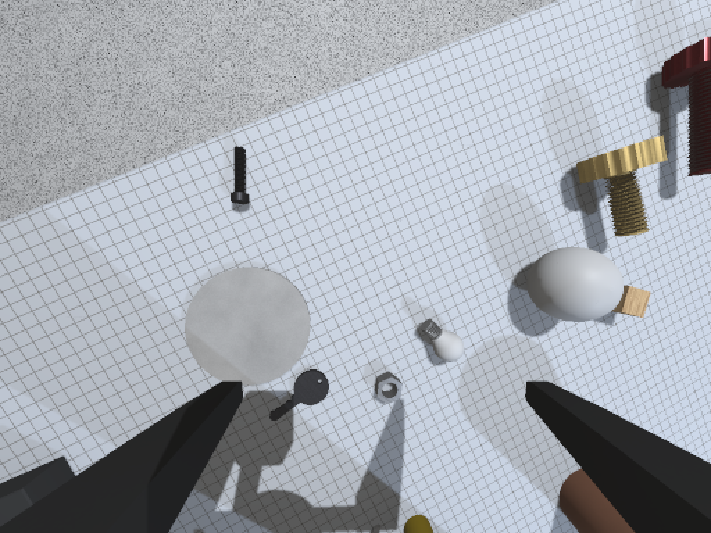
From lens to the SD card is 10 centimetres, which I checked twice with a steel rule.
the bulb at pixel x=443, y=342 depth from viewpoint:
19.8 centimetres
